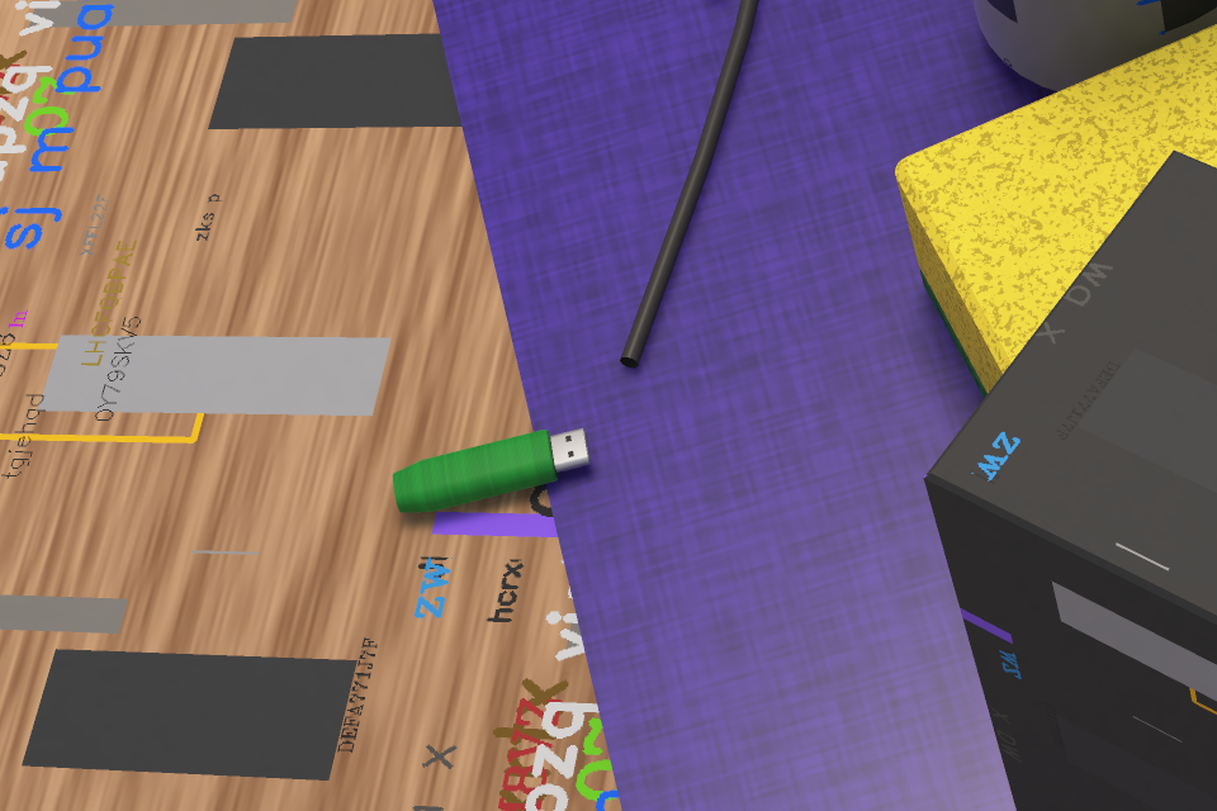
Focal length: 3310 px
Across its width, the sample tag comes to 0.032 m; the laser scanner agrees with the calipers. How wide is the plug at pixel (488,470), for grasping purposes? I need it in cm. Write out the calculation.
Depth ≈ 63.3 cm
Edges: (485, 444), (498, 494)
Apparent size = √((498 - 485)² + (494 - 444)²) = 52 px
Real size = depth · apparent size / focal length = 63.3 · 52 / 3310 = 1.0 cm
